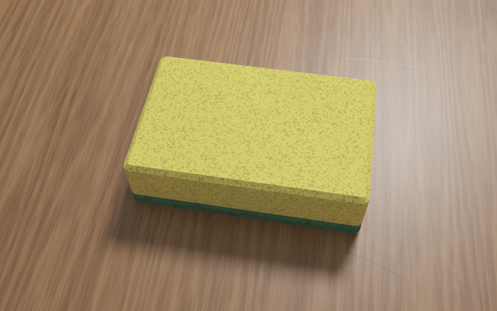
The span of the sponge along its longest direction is 10.1 cm.
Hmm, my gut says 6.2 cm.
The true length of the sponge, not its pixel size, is 10.1 cm.
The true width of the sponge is 7 cm.
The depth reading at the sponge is 24.7 cm.
